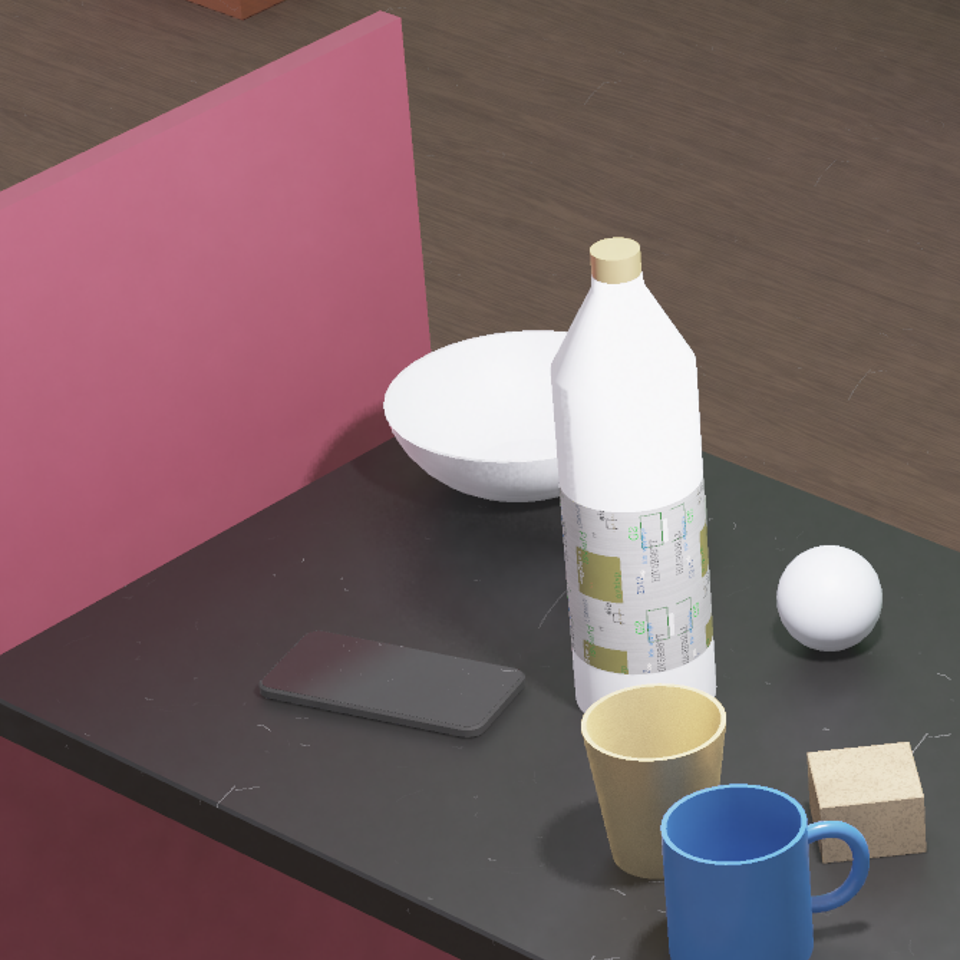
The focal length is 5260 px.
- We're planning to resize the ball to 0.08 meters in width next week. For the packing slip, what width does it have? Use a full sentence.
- The span of the ball from edge to edge is 0.07 meters.
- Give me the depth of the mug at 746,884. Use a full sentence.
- The camera is separated from the mug at 746,884 by 2.97 meters.
